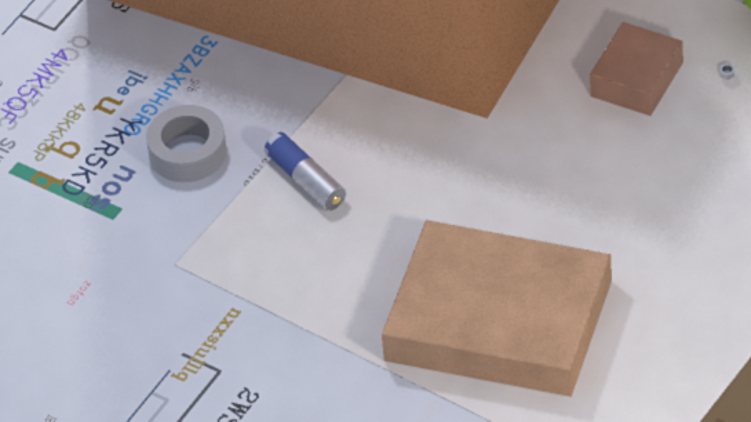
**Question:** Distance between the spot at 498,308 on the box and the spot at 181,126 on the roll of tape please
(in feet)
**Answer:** ~0.9 feet

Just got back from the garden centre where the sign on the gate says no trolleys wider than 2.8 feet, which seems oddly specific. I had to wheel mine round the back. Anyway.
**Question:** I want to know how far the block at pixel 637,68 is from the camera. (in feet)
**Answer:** ~10.7 feet

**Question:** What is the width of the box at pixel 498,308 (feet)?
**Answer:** ~0.4 feet

